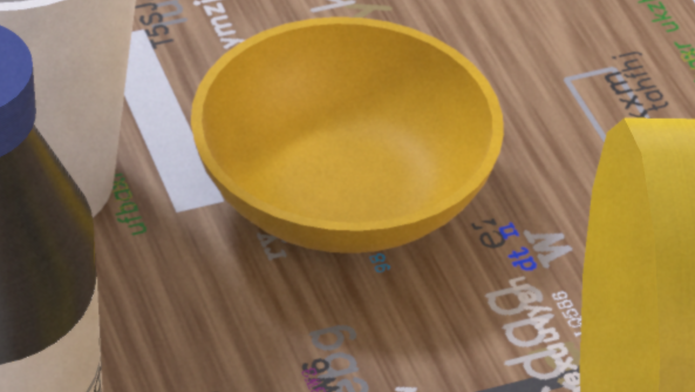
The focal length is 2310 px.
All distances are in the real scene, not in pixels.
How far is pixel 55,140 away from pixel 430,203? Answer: 110 mm
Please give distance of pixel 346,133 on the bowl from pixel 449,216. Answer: 60 mm
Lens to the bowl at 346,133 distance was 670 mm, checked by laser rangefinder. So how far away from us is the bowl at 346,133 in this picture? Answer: 670 mm
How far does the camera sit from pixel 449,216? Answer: 622 mm
